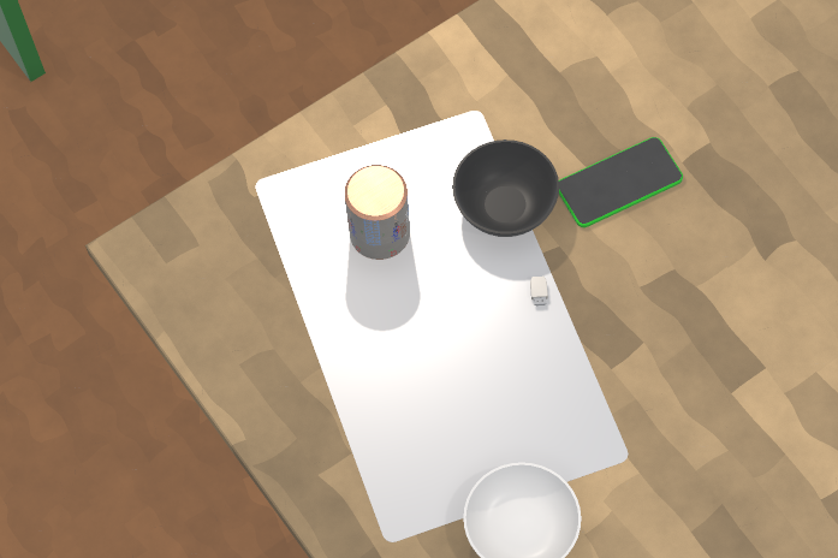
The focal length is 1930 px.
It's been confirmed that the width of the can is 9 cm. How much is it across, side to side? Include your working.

Actual size = 9.0 cm (given)
There's nothing to calculate: the width is 9.0 cm.
